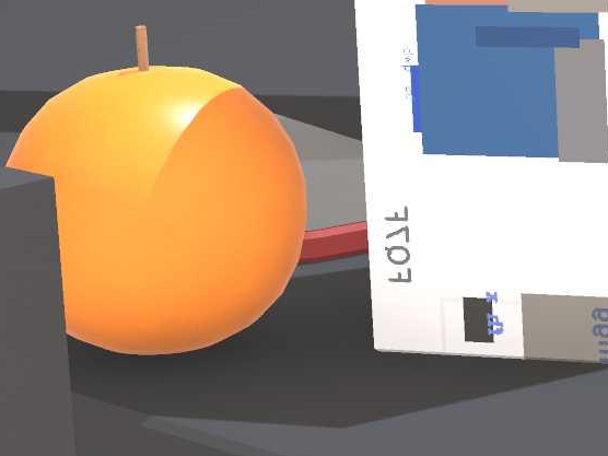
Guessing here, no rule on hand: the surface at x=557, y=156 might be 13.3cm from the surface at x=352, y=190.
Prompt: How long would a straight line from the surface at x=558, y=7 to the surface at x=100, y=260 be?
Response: 11.5cm.

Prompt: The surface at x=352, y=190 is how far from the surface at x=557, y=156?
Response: 16cm.

